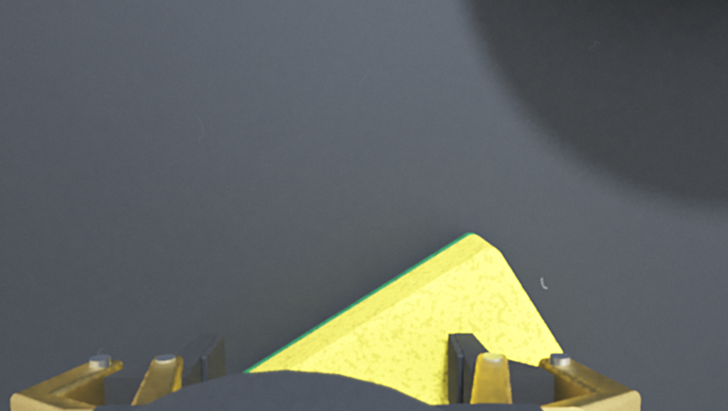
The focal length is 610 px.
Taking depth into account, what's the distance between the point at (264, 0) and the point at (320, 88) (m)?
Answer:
0.035m
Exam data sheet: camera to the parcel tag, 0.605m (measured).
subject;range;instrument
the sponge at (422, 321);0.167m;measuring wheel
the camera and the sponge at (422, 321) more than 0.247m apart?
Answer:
No
